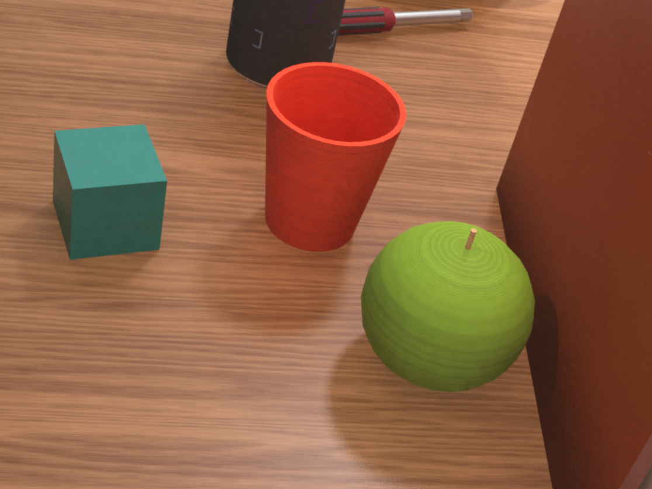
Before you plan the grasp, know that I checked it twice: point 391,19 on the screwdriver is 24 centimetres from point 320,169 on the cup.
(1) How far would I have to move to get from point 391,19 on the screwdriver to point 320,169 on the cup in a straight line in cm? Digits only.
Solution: 24
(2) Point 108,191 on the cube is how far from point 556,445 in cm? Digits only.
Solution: 23
